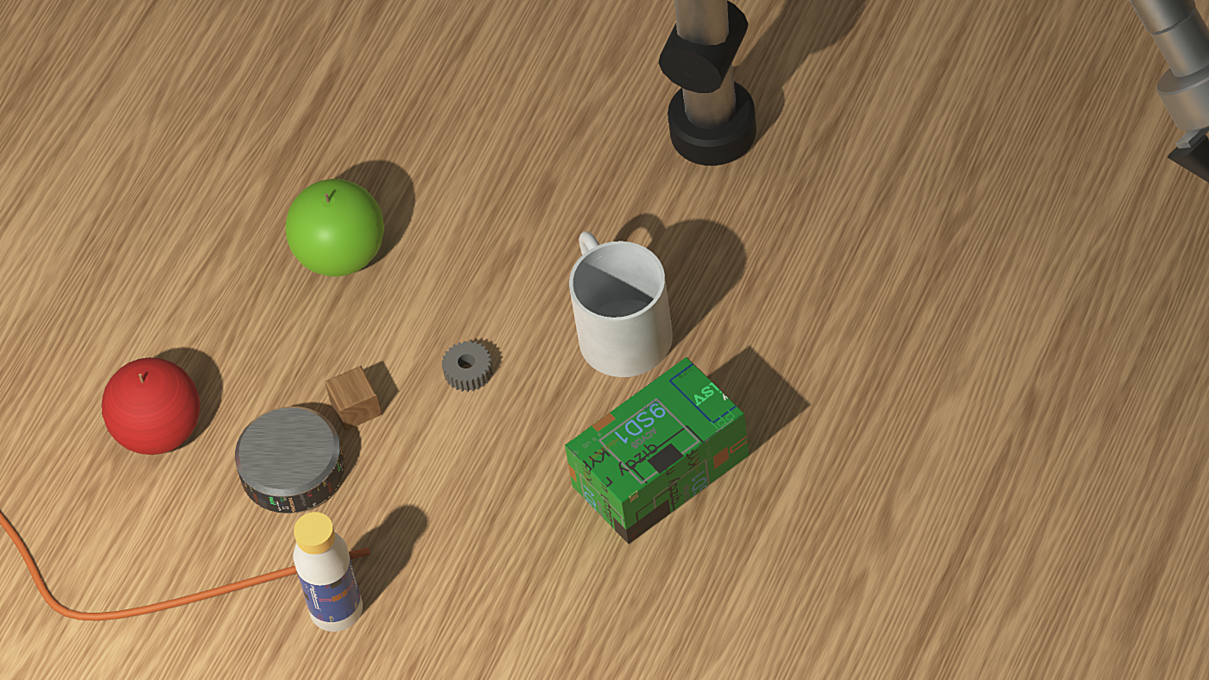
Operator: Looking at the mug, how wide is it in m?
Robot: It's about 0.08m across.
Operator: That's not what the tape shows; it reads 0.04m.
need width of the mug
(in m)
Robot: That's given as 0.04m.
